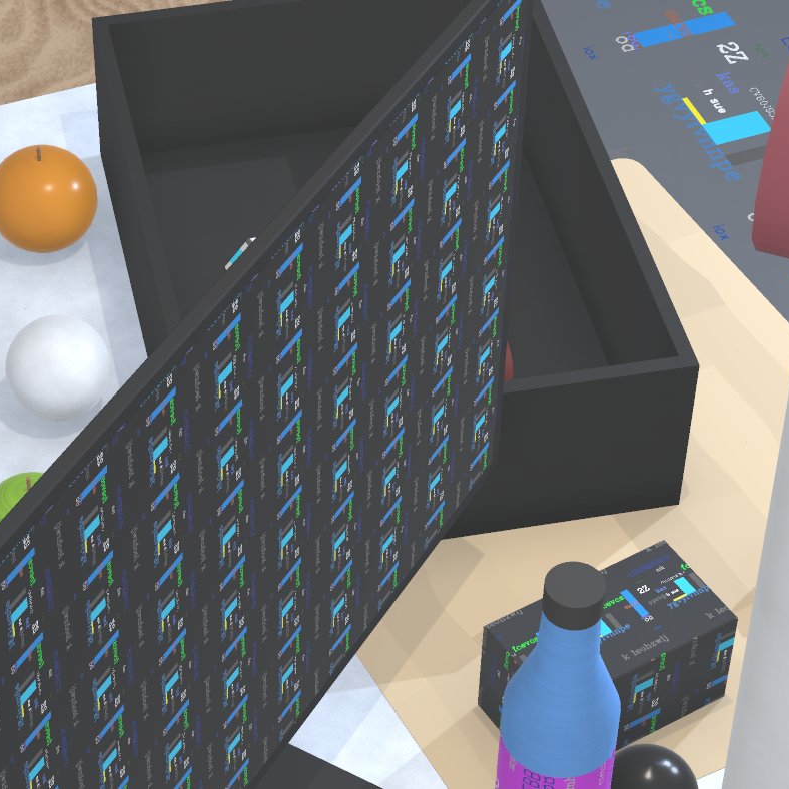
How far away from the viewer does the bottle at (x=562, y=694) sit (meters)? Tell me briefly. Depth: 1.37 m.
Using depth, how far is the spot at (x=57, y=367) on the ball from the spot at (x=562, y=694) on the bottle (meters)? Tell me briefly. roughly 0.46 m
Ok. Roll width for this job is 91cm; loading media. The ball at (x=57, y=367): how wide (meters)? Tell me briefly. Something like 0.07 m.
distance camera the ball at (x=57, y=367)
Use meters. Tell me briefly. Approximately 1.7 m.
